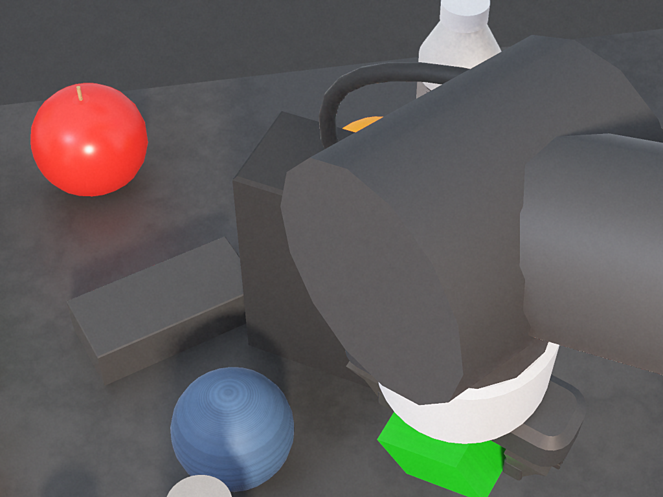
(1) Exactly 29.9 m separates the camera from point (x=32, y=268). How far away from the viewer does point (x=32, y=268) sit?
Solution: About 29.9 in, going by the photo. Is 29.9 m a typo?
